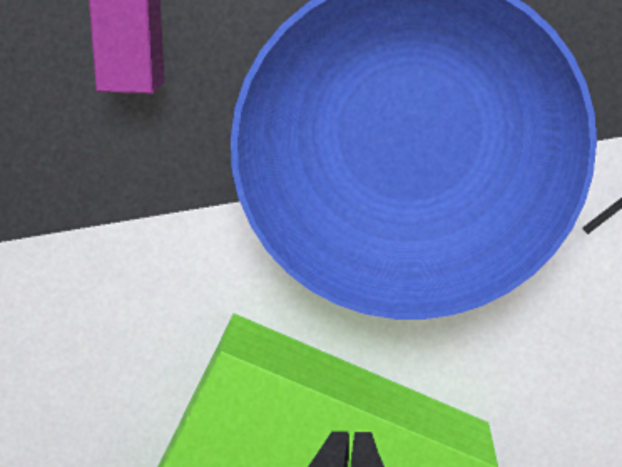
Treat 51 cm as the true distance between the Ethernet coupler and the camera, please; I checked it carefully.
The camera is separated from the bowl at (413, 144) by 42 cm.
